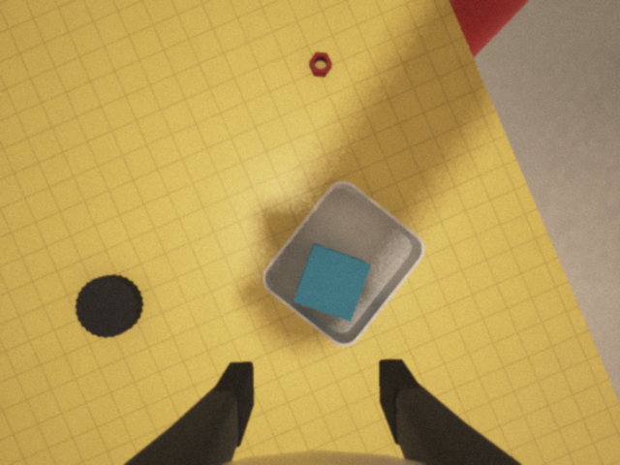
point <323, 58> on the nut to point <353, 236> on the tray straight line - 6.9 inches
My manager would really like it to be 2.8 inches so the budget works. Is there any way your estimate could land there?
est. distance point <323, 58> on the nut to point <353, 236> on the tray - 6.9 inches
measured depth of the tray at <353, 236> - 13.3 inches
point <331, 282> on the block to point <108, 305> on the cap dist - 8.5 inches
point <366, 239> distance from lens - 13.3 inches
